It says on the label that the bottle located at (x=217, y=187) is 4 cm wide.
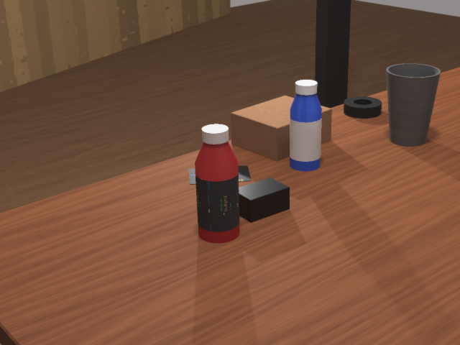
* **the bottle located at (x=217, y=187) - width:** 4 cm
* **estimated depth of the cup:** 88 cm
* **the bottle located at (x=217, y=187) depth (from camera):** 67 cm
